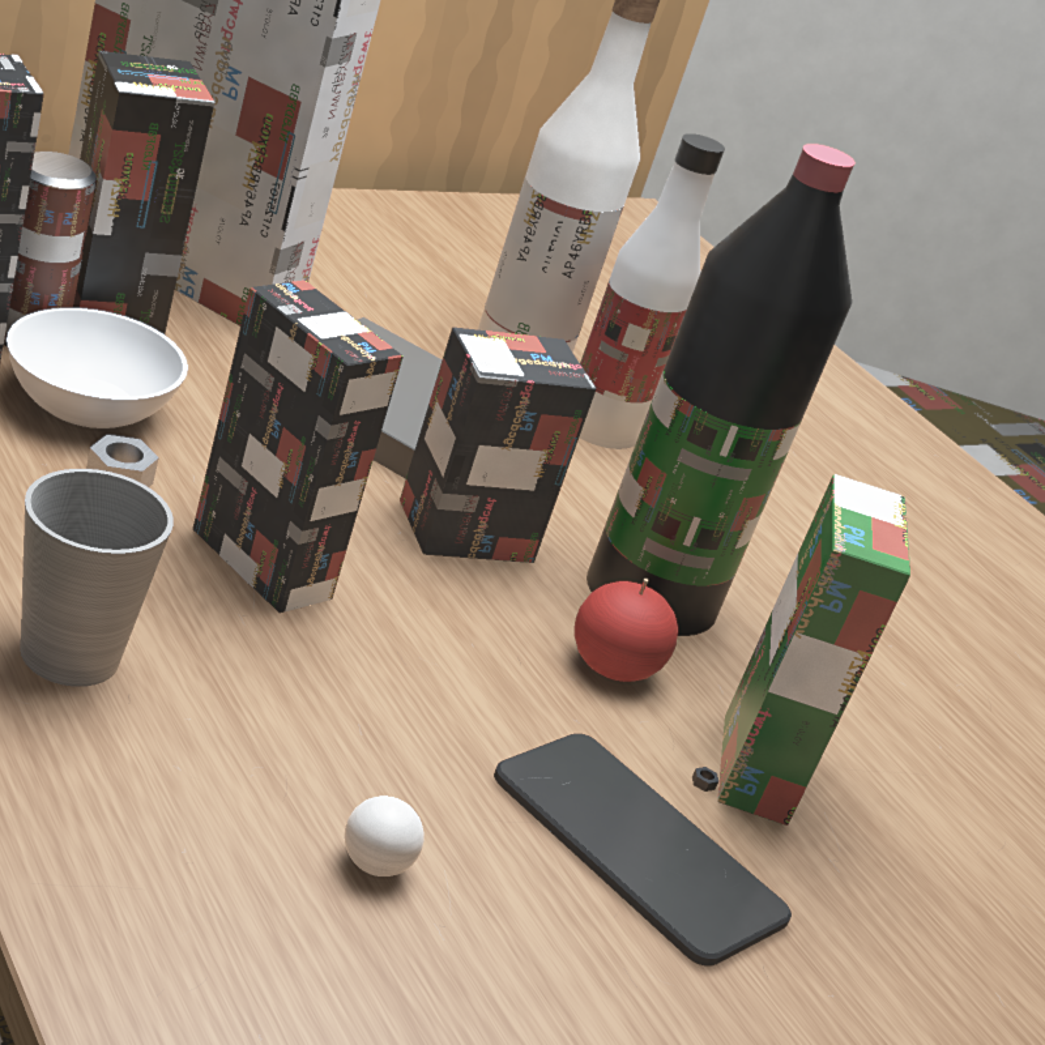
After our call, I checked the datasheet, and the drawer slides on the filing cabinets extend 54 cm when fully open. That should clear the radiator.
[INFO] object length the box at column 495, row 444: 14.8 cm
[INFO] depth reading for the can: 127 cm
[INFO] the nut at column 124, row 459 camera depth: 121.6 cm
